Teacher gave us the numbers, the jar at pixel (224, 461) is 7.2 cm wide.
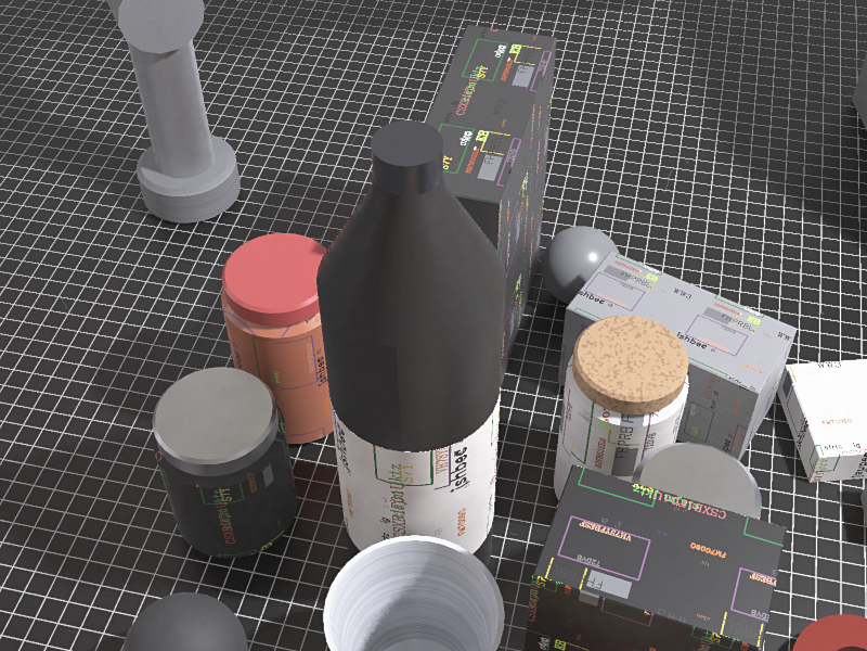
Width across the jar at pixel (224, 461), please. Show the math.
Actual span = 7.2 cm (as stated)
Answer: 7.2 cm
